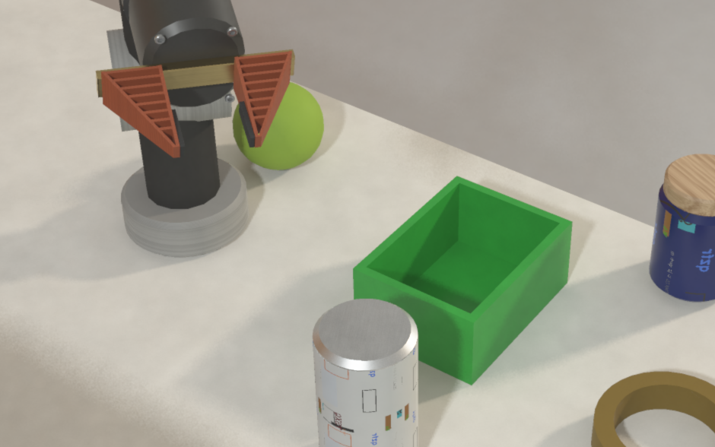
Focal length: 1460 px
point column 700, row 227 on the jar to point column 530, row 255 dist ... 12.5 centimetres
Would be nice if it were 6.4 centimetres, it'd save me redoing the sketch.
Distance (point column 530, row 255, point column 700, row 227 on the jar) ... 12.5 centimetres
